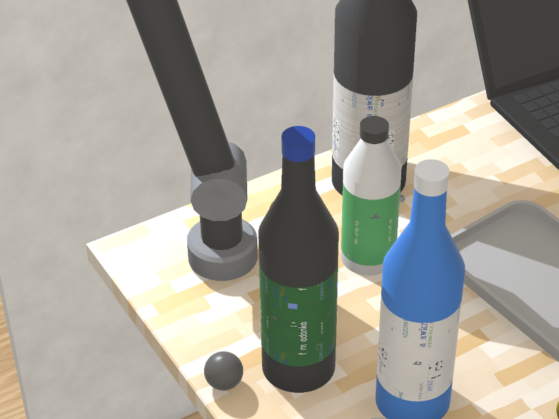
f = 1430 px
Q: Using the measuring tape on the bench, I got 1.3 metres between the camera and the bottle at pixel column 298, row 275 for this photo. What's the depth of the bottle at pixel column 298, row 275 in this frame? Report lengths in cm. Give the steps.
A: Depth ≈ 130.0 cm, as given
So the depth is 130.0 cm.
